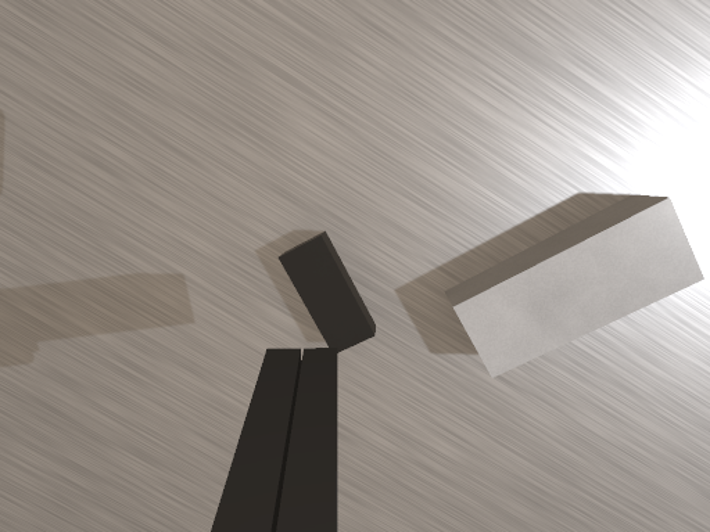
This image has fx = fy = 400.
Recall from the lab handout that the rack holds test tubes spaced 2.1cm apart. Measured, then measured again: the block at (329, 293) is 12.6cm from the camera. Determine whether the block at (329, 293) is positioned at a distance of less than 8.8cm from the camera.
no
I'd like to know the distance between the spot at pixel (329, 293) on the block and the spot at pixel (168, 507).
11.7cm
